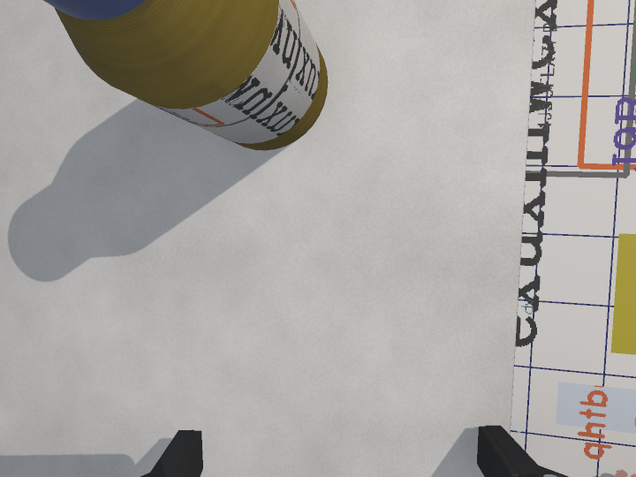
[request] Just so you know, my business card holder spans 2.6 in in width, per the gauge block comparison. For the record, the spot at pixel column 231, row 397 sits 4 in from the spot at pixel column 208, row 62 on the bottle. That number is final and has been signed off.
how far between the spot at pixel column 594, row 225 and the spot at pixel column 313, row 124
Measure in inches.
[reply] Approximately 3.1 in.
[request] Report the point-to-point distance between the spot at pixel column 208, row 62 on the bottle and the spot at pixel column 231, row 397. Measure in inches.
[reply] 4 in.
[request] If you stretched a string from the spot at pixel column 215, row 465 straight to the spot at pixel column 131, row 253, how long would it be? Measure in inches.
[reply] Approximately 2.8 in.
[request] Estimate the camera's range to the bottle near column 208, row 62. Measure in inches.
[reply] Approximately 2.9 in.
